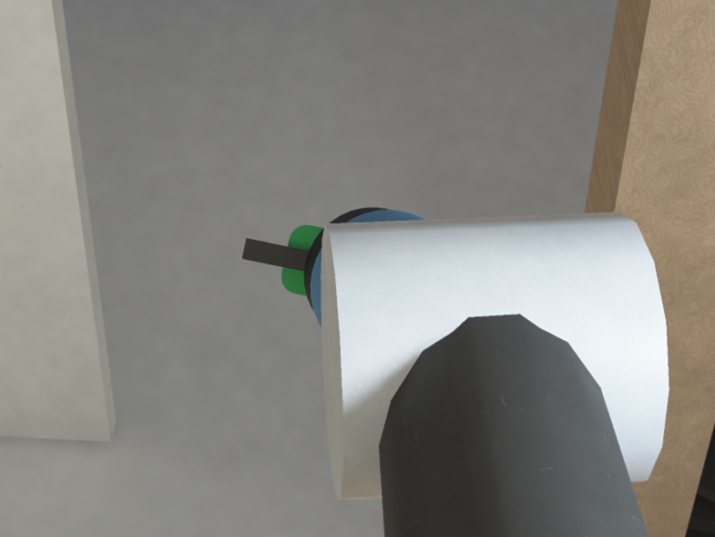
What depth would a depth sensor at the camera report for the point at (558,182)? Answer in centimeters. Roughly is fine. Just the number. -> 254
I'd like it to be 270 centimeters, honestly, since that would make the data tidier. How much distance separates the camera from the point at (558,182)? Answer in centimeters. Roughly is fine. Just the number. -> 254
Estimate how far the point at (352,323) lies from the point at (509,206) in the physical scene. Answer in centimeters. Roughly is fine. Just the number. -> 212
